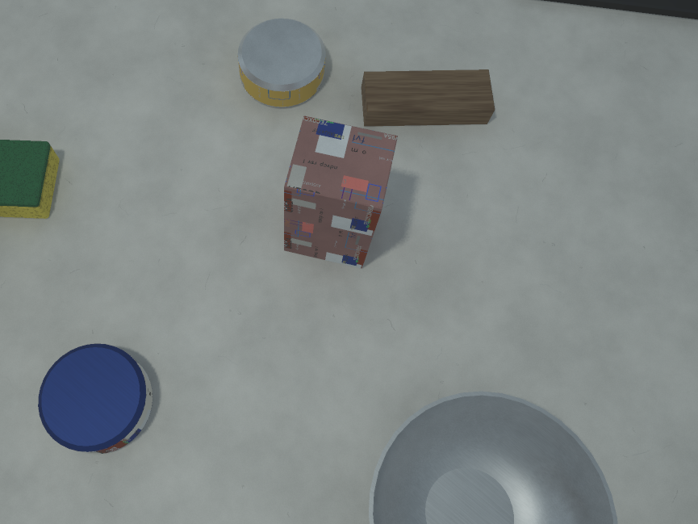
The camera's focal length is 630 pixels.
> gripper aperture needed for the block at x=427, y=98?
52 mm
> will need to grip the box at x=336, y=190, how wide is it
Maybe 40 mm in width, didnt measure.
72 mm
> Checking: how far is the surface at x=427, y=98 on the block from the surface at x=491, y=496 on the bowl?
358 mm
